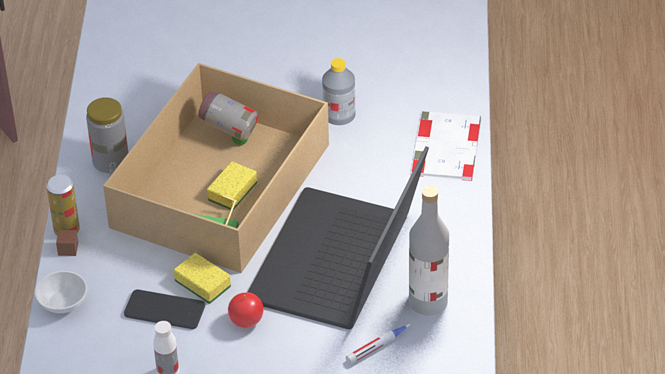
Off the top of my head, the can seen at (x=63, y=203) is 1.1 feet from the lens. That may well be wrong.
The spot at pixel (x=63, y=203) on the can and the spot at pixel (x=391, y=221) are 2.2 feet apart.
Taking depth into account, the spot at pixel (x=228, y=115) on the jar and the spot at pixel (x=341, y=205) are 1 foot apart.
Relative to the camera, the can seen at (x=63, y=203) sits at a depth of 14 feet.
